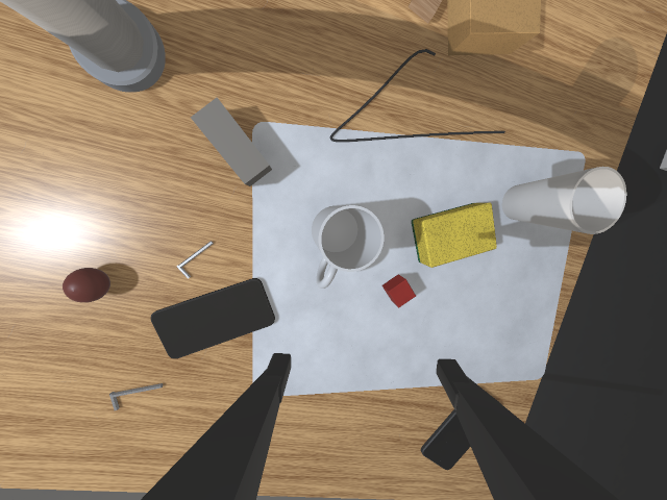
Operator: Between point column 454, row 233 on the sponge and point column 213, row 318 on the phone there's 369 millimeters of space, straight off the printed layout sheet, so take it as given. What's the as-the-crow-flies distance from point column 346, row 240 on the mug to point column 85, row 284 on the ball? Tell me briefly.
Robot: Straight line: 332 millimeters.
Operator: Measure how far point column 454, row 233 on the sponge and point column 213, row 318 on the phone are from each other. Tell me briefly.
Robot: Straight line: 369 millimeters.
